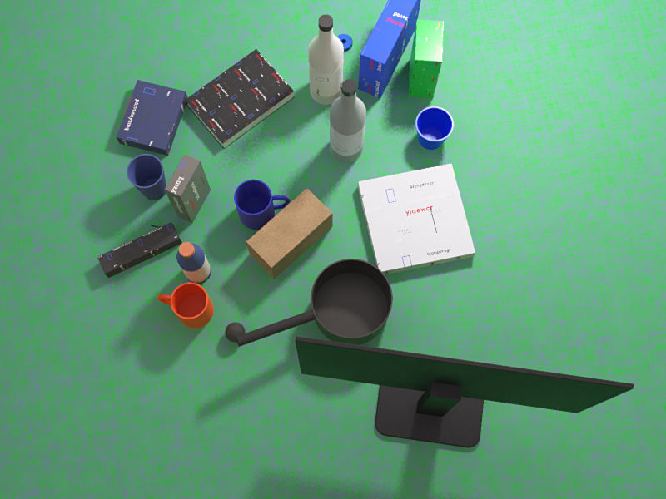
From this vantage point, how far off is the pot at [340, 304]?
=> 6.3 feet
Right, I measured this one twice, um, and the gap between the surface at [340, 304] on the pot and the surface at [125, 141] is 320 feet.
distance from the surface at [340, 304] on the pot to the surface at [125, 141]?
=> Roughly 2 feet. The 320 feet figure must have the wrong number or unit.
